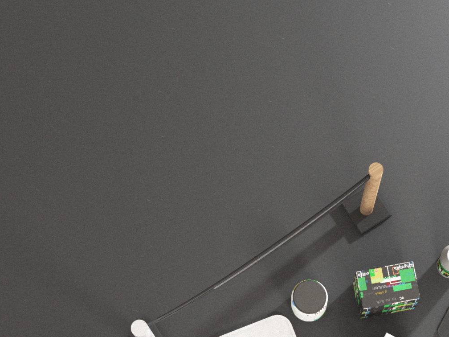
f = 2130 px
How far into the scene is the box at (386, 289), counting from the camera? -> 3.61 meters
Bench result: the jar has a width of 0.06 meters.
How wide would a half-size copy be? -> 0.03 meters
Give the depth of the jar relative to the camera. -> 3.59 meters
